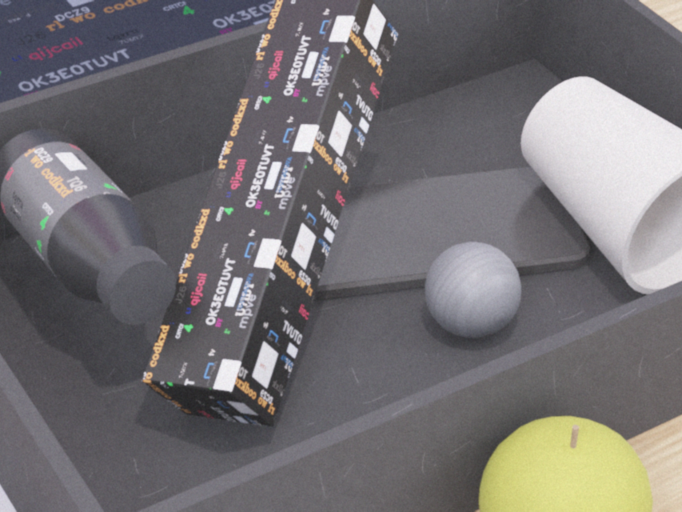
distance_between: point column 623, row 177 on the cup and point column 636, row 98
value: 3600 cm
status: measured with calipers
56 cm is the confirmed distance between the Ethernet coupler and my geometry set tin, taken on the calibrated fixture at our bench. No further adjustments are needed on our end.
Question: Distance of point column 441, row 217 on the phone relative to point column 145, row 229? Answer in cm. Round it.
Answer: Approx. 17 cm

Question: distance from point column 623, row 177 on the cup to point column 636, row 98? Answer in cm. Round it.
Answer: It looks closer to 12 cm, so I'd double-check that 3600 cm.

